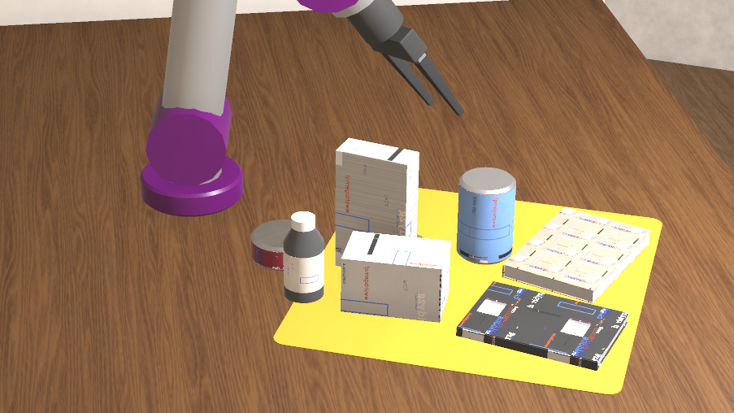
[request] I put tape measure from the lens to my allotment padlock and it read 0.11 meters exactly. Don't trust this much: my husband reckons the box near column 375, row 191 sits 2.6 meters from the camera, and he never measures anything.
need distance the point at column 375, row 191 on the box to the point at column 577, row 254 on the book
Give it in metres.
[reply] about 0.29 m
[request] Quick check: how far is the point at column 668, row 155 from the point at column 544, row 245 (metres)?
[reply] about 0.38 m
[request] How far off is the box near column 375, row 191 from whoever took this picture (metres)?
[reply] about 2.23 m
